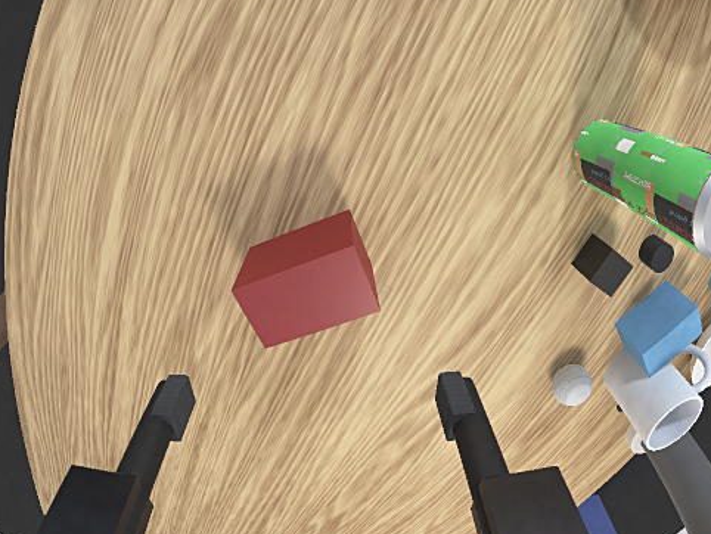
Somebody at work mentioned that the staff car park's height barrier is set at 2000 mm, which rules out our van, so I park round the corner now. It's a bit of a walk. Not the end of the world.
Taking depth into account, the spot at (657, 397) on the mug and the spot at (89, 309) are 511 mm apart.
